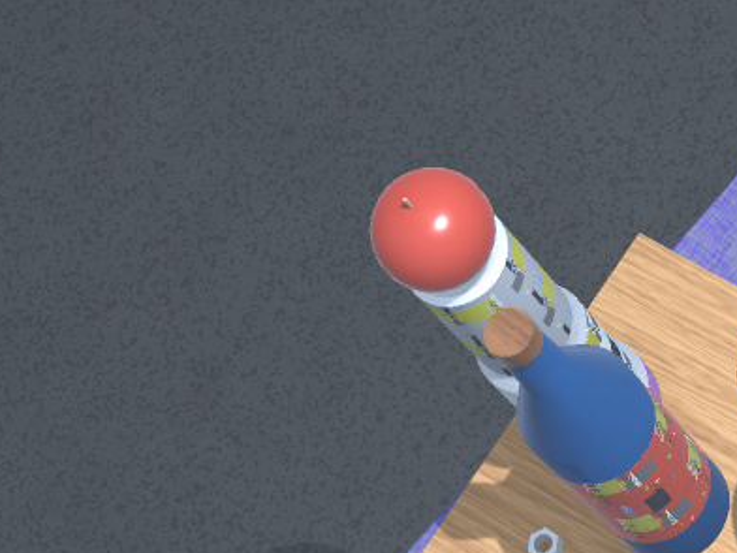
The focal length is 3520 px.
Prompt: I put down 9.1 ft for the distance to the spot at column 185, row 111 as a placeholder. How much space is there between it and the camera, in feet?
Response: 11

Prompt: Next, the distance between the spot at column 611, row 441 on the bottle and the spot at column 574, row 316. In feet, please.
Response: 0.4

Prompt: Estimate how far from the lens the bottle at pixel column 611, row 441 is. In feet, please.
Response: 6.8

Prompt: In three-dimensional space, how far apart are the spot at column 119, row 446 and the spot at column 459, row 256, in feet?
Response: 4.2

